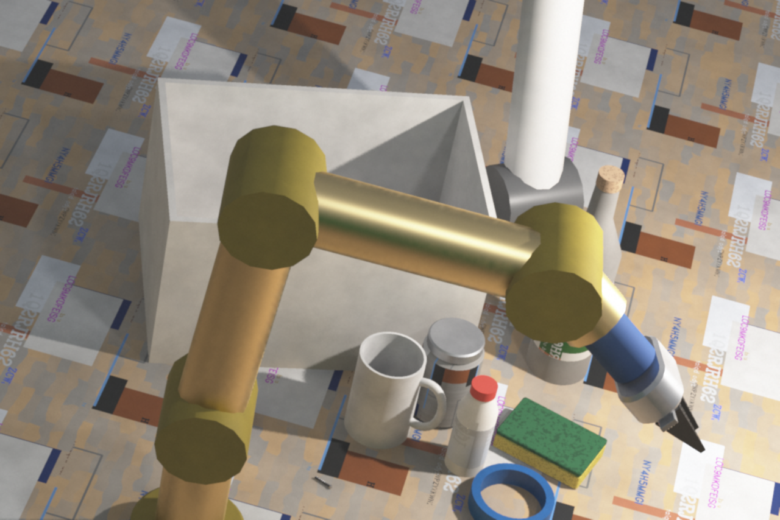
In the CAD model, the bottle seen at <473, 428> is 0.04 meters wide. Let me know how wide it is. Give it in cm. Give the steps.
Actual size ≈ 4.0 cm (your figure)
So the width is 4.0 cm.
